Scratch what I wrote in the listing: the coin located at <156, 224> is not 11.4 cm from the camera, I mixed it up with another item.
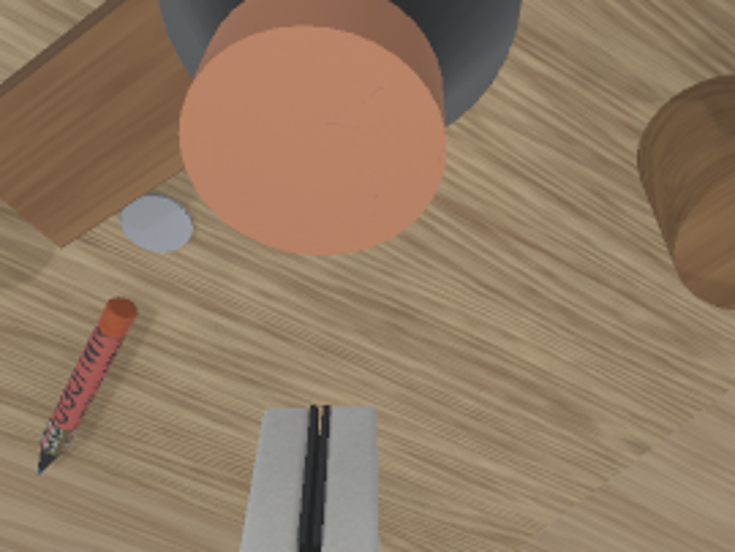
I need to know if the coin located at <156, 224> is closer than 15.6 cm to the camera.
no

